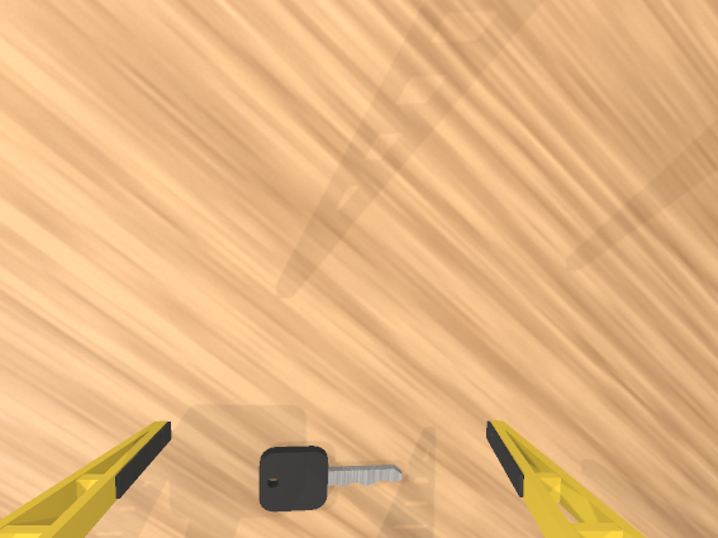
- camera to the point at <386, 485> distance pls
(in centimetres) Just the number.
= 19.1
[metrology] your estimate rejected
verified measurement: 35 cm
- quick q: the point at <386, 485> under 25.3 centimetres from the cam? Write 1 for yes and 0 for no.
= 0
